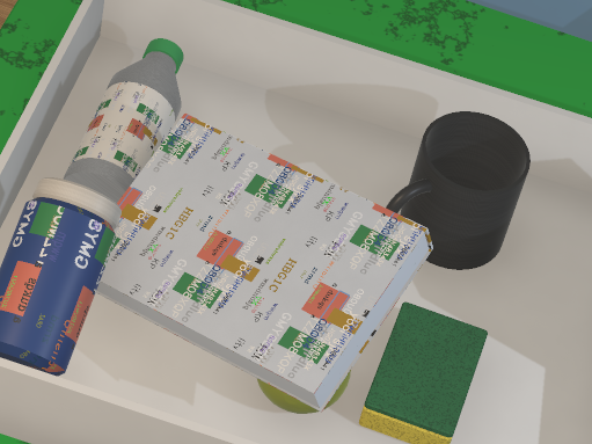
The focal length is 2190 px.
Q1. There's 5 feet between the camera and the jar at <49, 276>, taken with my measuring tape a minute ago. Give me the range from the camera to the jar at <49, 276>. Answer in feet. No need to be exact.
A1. 5 feet, as you mentioned.

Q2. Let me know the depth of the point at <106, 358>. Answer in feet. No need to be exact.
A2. 5 feet.

